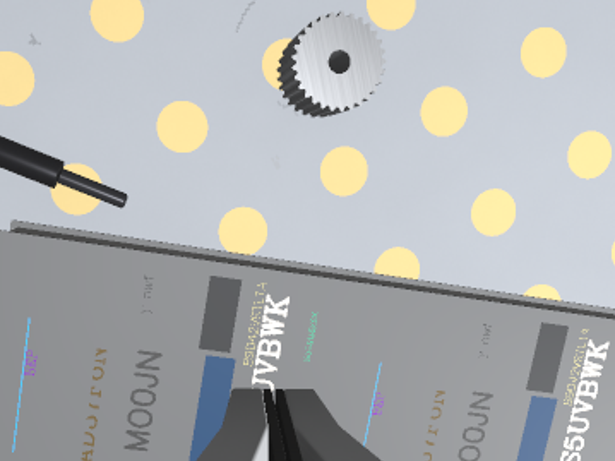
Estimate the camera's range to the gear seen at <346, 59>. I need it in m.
0.151
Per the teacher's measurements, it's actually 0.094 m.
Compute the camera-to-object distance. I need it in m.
0.094
